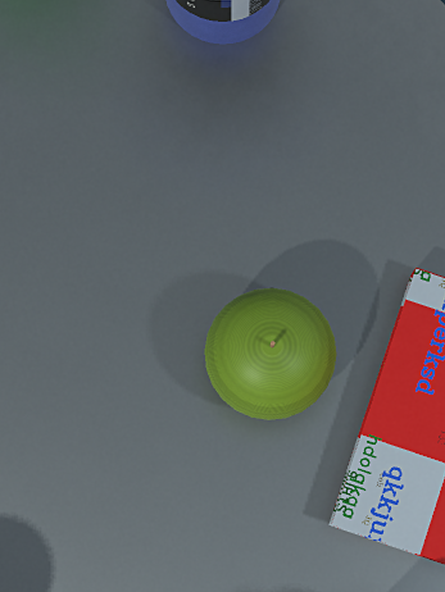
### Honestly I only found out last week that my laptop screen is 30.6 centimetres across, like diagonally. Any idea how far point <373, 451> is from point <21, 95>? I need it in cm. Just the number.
31.9

